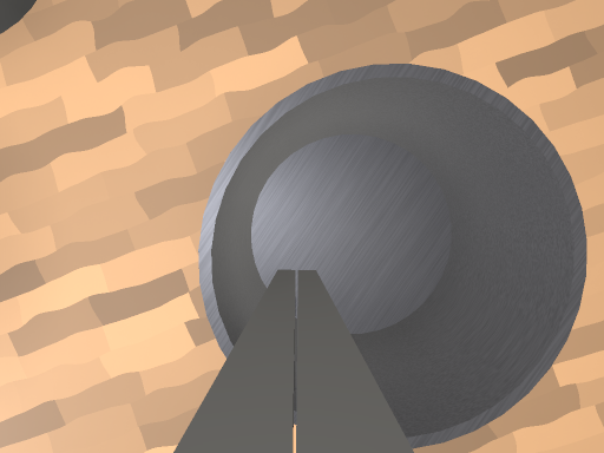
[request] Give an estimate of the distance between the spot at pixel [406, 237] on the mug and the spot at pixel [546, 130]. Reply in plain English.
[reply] Roughly 76 mm.
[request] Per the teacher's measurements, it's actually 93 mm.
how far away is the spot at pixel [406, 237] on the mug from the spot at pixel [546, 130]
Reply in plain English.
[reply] I get 93 mm.
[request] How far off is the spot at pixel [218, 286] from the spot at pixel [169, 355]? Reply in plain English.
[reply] It comes to 116 mm.
